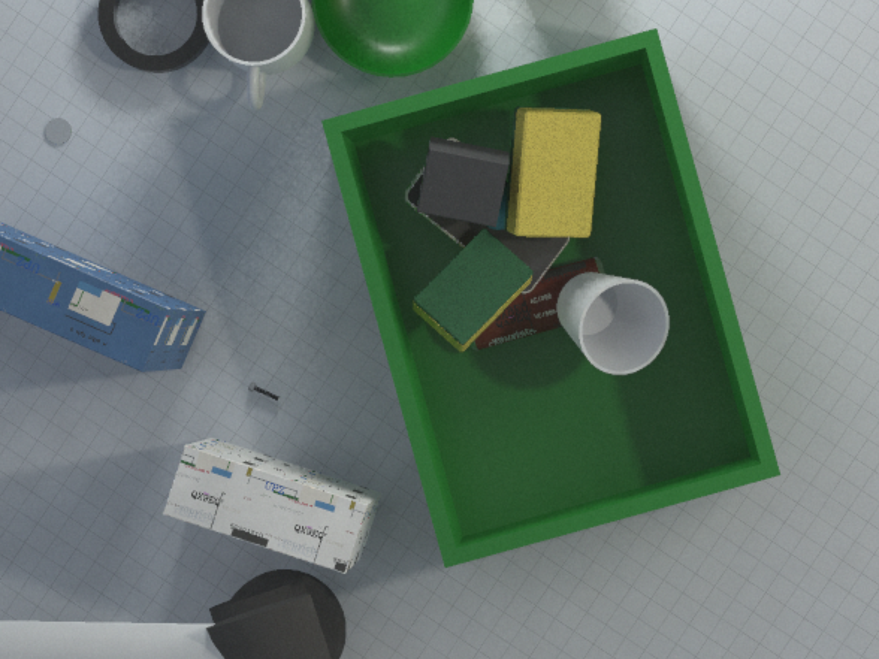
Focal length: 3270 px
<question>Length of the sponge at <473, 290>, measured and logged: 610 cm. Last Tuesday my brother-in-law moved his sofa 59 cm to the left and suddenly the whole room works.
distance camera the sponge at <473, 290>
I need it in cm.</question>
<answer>Somewhere near 286 cm.</answer>
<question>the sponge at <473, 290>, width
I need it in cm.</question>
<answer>My estimate is 6 cm.</answer>
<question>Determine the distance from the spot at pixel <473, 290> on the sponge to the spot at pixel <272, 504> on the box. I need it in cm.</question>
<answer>About 26 cm apart.</answer>
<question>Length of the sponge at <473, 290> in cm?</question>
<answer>Roughly 10 cm. The 610 cm figure must have the wrong number or unit.</answer>
